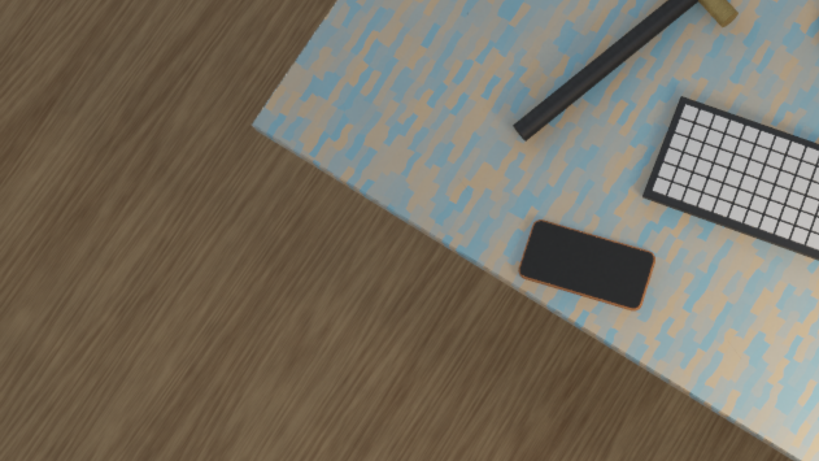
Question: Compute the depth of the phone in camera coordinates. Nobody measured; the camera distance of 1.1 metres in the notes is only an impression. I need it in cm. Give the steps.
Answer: True size ≈ 14.9 cm
Opposite edges: (526, 247), (648, 283)
Size in the image = √((648 - 526)² + (283 - 247)²) = 127 px
Focal length ≈ 1880 px
Distance from the camera = focal length · true size / size in the image = 1880 · 14.9 / 127 = 220.6 cm
